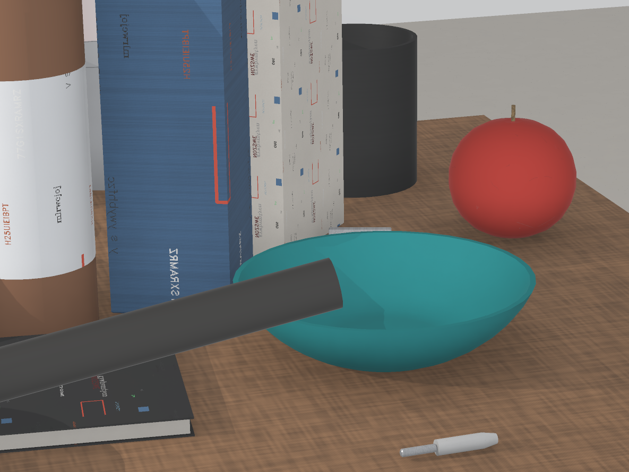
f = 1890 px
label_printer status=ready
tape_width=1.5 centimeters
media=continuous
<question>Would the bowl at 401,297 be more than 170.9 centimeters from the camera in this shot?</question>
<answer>nope</answer>
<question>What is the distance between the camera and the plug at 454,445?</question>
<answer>89.5 centimeters</answer>
